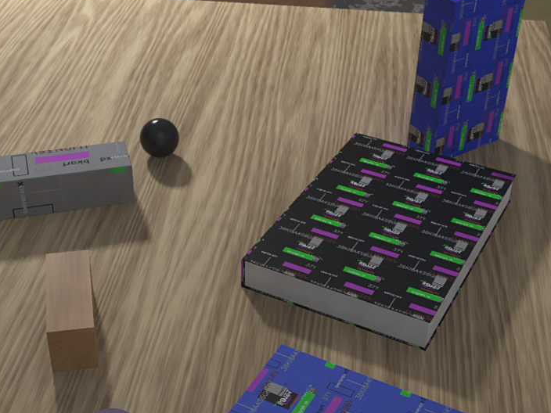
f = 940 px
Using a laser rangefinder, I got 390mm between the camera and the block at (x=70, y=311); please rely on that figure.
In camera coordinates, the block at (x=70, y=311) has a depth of 390mm.
